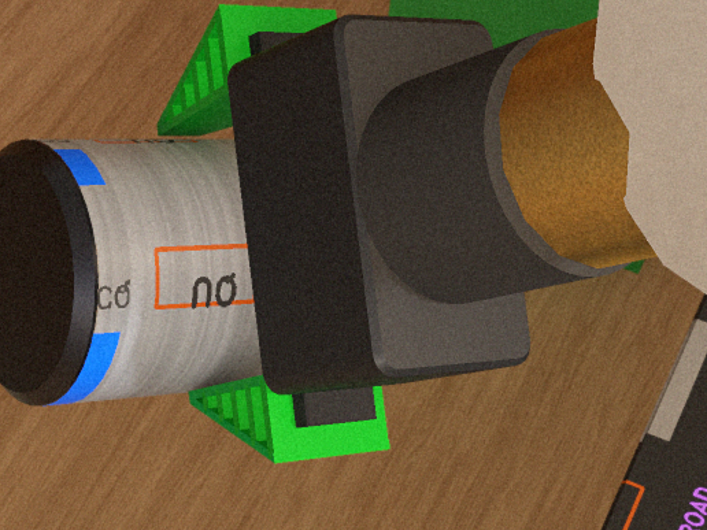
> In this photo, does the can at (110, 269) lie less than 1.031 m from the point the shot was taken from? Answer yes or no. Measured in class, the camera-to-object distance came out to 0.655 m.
yes
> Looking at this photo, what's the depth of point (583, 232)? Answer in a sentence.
It's 0.529 m away.
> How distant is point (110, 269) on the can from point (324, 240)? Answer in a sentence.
I get 0.094 m.
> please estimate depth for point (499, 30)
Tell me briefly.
Depth: 2.788 m.
